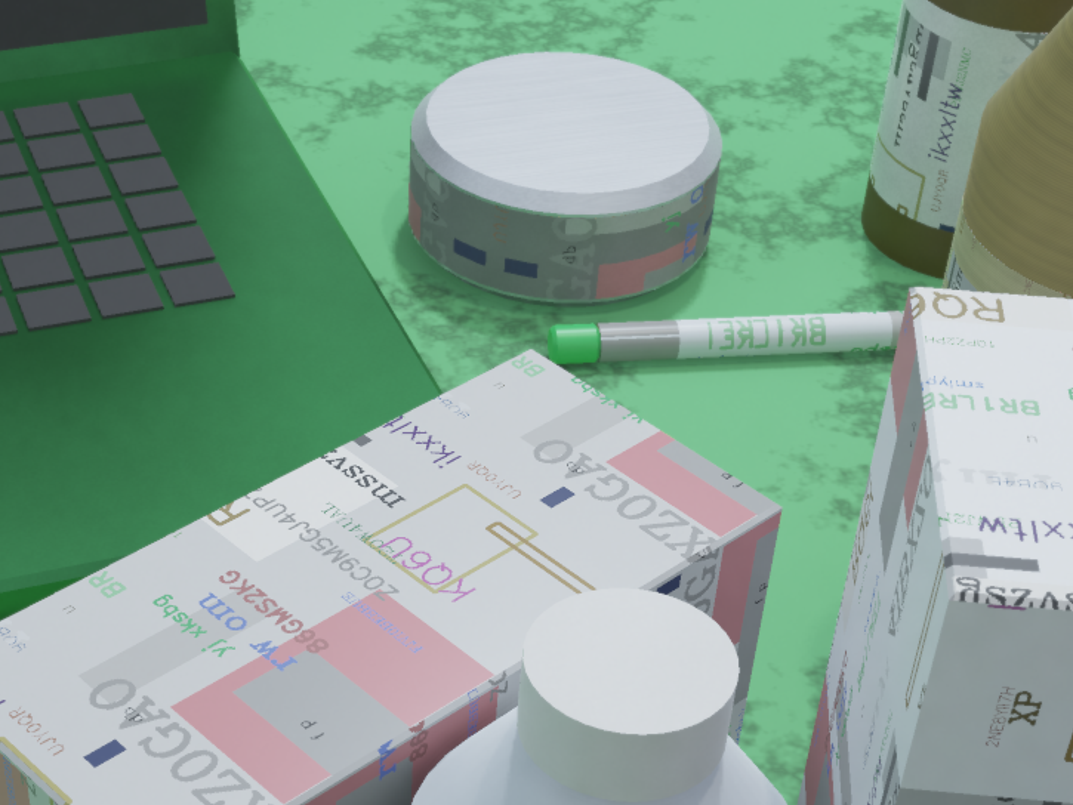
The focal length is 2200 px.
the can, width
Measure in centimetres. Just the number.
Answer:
8.2
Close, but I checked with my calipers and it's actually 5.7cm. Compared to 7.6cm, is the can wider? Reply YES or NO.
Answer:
NO.
